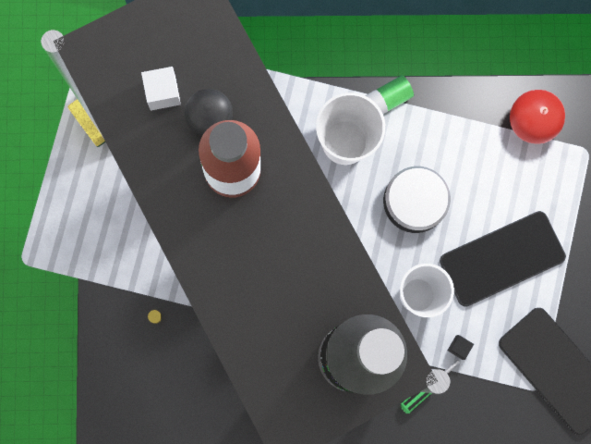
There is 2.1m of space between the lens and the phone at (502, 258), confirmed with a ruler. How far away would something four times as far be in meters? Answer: 8.4m
